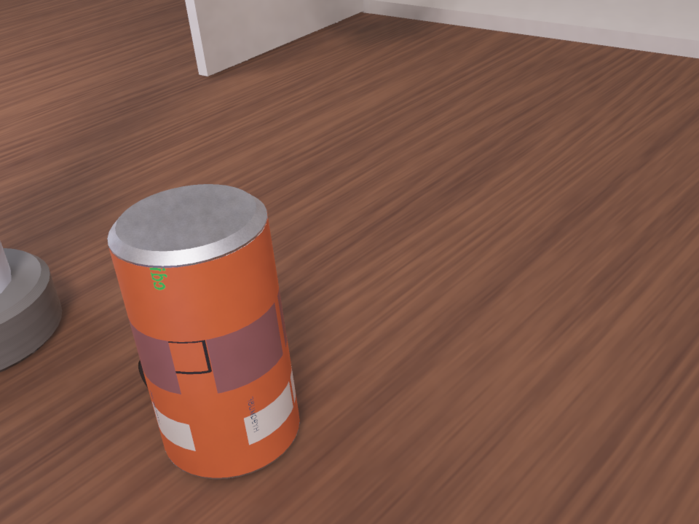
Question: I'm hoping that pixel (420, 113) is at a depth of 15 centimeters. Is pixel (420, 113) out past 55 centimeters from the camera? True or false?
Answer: true

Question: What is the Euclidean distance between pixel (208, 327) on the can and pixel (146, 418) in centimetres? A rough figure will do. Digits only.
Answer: 11

